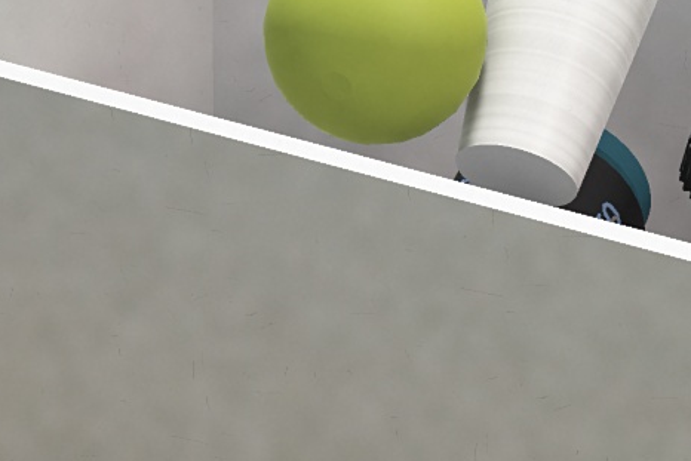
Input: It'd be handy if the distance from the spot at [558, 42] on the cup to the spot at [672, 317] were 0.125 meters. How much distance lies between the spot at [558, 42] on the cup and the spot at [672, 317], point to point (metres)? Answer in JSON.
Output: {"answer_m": 0.152}
